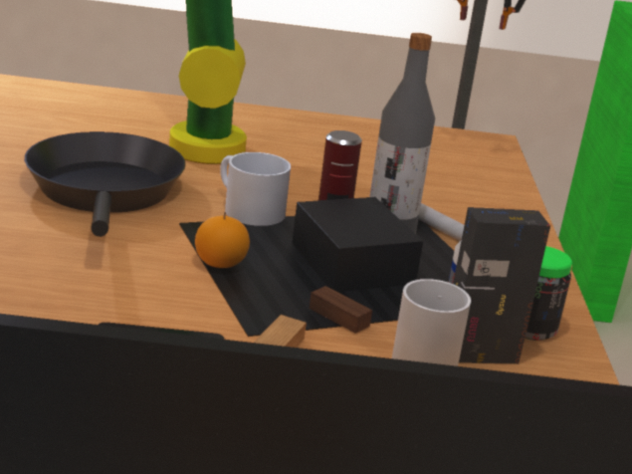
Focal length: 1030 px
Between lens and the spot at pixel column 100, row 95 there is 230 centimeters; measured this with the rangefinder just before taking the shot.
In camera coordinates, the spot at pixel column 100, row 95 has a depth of 230 centimeters.
